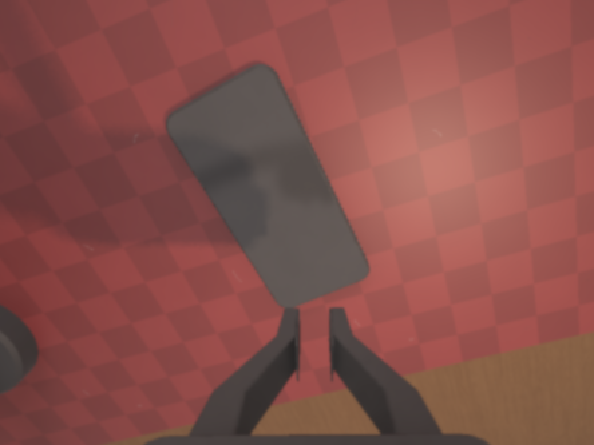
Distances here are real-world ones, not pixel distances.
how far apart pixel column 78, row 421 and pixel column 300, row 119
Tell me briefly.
Just about 34.3 centimetres.
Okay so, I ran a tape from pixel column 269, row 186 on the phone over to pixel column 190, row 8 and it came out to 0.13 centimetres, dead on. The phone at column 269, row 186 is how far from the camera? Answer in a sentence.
I'd estimate 21.7 centimetres.
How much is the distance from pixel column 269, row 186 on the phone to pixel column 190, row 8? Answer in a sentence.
That 0.13 centimetres doesn't fit this picture. I'd estimate 10.3 centimetres.
